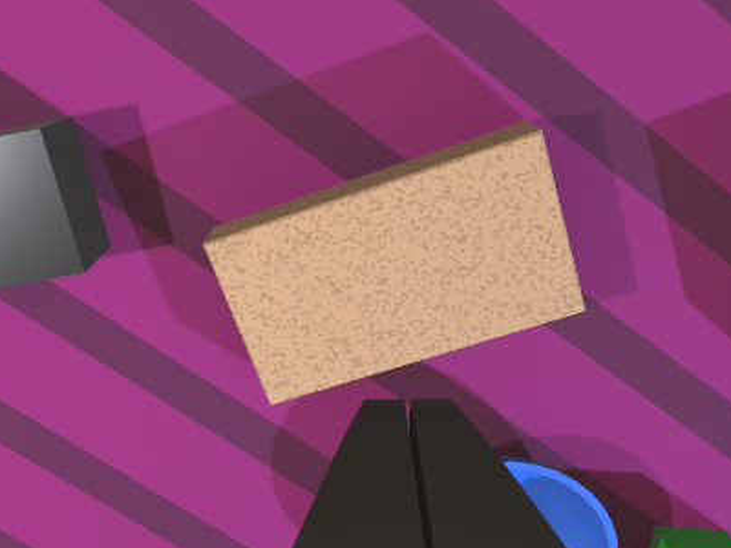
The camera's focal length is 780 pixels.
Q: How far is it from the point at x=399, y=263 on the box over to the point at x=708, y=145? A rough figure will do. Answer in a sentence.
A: Taking depth into account, the point at x=399, y=263 on the box and the point at x=708, y=145 are 11cm apart.
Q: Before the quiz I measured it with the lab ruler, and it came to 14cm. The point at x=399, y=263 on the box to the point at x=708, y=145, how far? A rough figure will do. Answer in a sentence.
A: Measured in 3D, the distance from the point at x=399, y=263 on the box to the point at x=708, y=145 is 14cm.
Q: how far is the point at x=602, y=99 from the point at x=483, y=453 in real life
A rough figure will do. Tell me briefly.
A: Straight-line distance, the point at x=483, y=453 to the point at x=602, y=99: 23cm.
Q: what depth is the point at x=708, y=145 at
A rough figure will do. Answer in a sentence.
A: The point at x=708, y=145 has a depth from the camera of 34cm.
